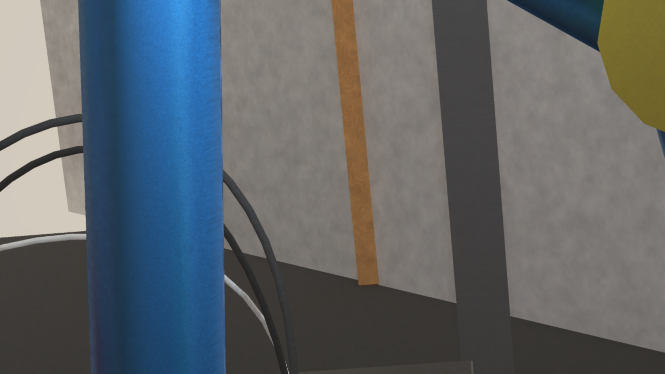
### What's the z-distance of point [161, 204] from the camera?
It's roughly 32.5 in from the lens.

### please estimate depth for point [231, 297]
It's about 175.4 in away.

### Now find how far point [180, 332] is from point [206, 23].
It's about 7.1 in.

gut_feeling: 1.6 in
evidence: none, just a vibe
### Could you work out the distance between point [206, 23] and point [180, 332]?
I'd say 7.1 in.

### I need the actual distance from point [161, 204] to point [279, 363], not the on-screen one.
About 15.7 in apart.

